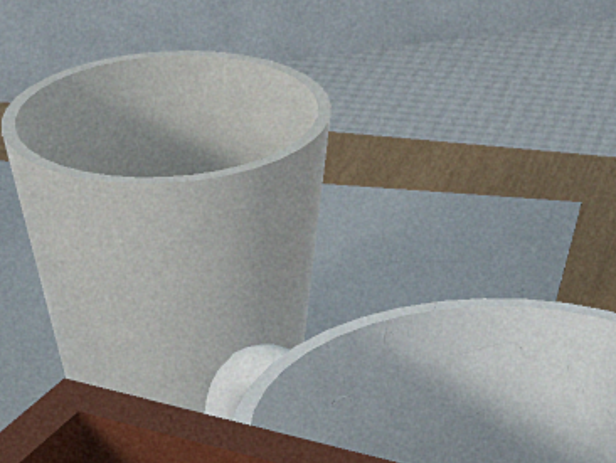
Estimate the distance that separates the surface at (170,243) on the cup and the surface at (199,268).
About 9 mm.
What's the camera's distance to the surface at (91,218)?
About 456 mm.
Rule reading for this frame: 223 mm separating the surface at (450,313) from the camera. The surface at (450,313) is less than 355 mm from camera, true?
Yes.
